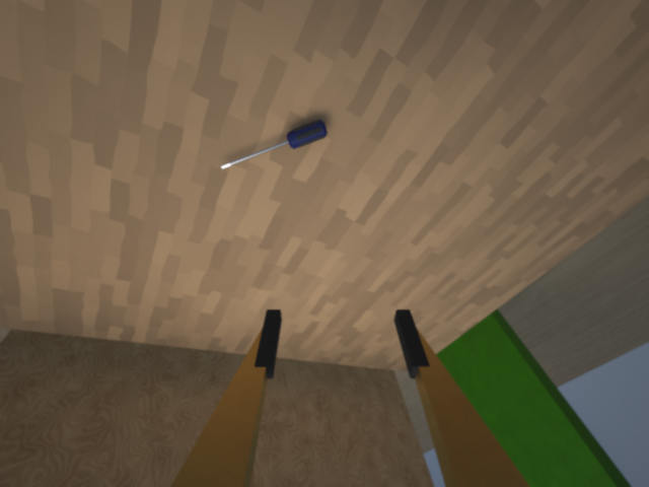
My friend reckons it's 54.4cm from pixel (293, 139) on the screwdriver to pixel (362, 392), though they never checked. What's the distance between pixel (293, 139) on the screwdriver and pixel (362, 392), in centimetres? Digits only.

69.5

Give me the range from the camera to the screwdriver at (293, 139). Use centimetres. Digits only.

29.6

